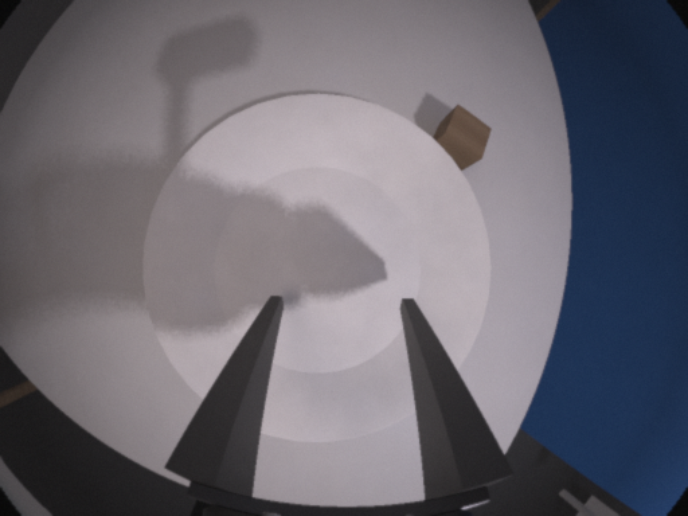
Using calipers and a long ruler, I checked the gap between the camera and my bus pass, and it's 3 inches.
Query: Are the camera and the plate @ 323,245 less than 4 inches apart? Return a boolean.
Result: false
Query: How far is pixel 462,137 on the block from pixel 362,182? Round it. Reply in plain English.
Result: Estimated: 3 inches.
